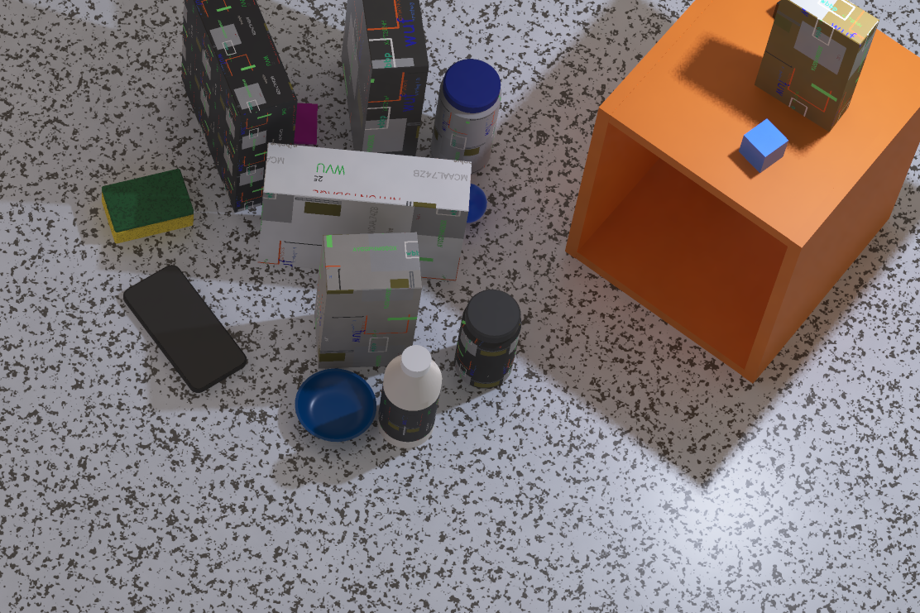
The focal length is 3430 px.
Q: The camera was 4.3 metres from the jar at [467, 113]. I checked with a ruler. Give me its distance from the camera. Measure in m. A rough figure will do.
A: 4.3
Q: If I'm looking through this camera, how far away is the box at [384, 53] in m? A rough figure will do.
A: 4.2
